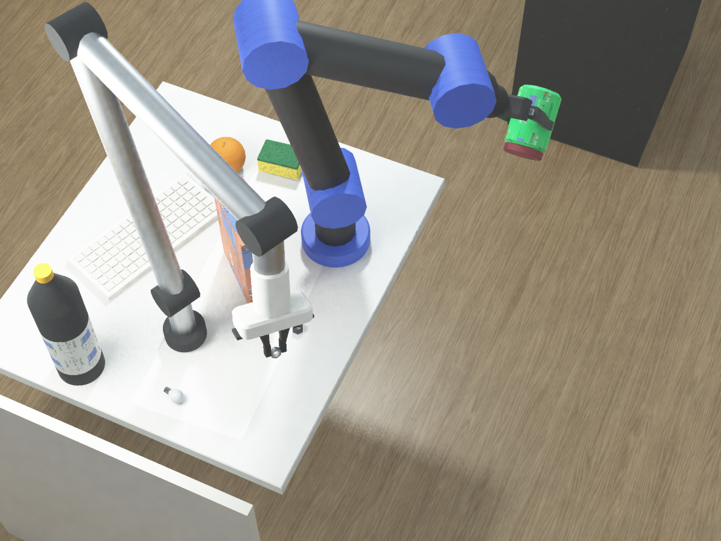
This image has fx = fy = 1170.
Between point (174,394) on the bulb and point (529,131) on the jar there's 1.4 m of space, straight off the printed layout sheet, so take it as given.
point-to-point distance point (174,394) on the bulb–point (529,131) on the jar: 1.4 m
